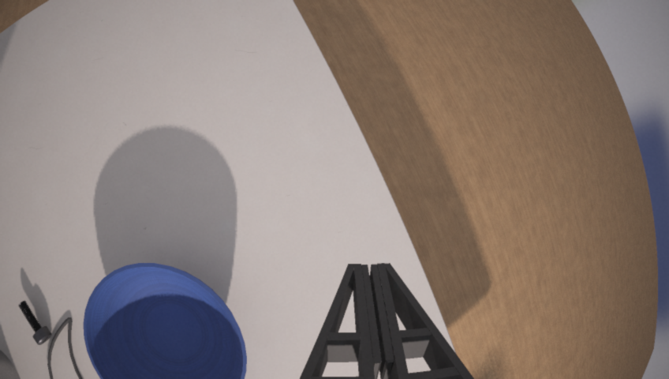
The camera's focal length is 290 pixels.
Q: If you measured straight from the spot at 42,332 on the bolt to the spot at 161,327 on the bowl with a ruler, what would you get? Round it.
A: 14 centimeters
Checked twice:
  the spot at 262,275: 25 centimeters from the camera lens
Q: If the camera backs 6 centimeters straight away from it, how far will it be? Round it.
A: 31 centimeters
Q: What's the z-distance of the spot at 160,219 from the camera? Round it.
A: 23 centimeters
